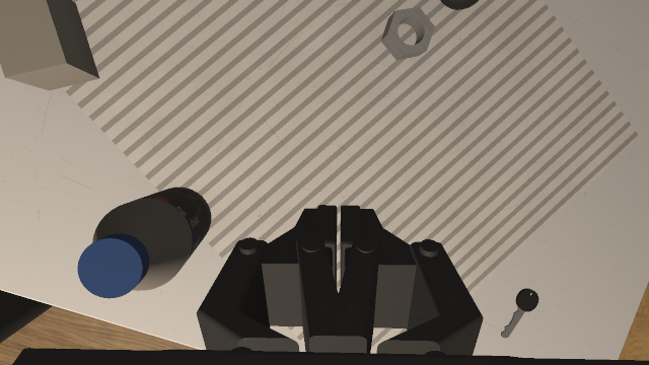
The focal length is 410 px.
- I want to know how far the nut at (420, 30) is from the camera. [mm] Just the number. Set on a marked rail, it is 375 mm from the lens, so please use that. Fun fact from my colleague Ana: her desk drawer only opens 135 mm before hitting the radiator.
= 375
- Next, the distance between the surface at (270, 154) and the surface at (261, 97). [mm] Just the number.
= 51
